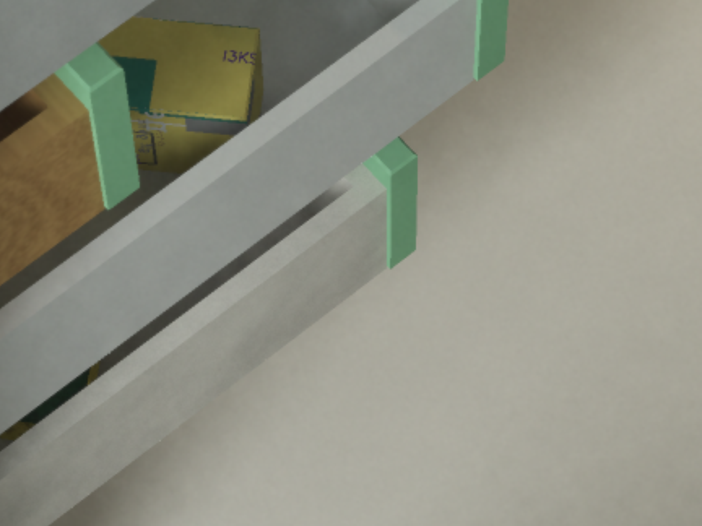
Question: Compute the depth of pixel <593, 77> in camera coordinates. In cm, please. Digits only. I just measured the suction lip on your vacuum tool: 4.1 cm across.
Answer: 135.2

